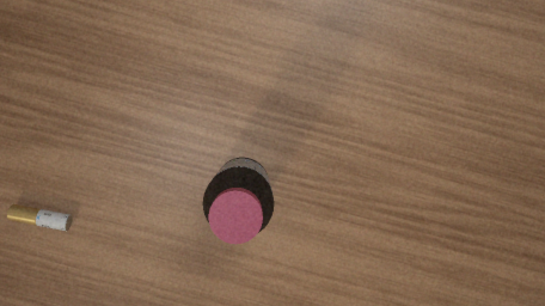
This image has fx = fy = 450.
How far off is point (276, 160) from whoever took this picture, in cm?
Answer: about 38.5 centimeters
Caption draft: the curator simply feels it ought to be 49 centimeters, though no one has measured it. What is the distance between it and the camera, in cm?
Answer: about 38.5 centimeters
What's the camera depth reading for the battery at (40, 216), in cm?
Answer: about 36.6 centimeters
